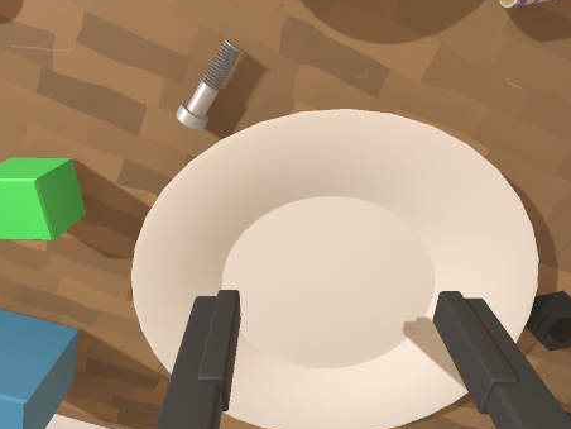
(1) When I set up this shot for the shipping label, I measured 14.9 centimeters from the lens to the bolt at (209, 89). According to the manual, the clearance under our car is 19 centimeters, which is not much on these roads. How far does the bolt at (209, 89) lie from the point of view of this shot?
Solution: 14.9 centimeters
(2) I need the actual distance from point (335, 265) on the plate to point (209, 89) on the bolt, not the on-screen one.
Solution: 10.5 centimeters
